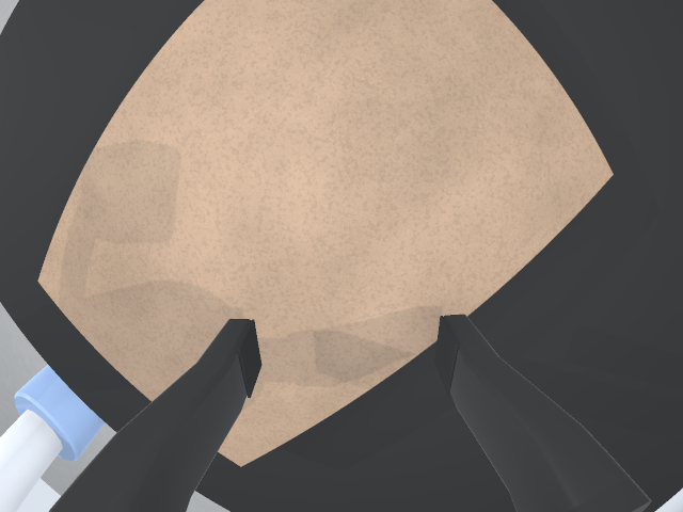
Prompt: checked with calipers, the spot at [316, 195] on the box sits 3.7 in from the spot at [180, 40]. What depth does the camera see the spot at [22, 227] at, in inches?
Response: 6.8 in.

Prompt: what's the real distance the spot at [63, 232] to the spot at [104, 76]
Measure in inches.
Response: 3.8 in.

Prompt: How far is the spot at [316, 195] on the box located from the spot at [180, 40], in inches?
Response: 3.7 in.

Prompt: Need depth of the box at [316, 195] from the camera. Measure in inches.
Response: 5.1 in.

